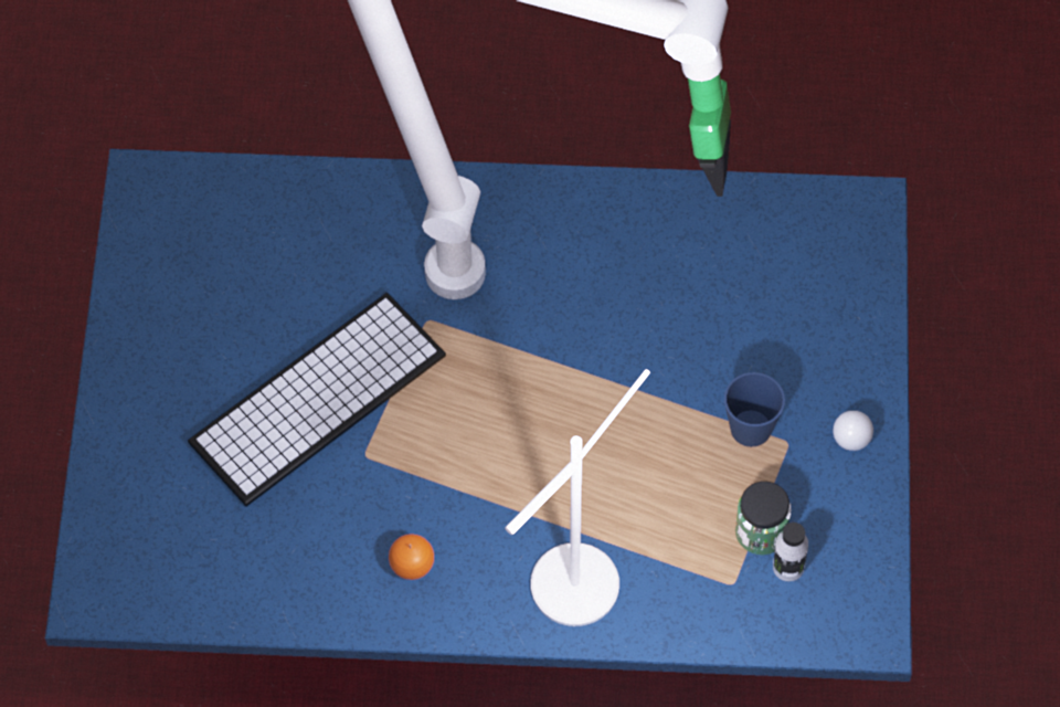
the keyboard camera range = 431 cm
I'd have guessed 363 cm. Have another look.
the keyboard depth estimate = 431 cm
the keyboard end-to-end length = 36 cm
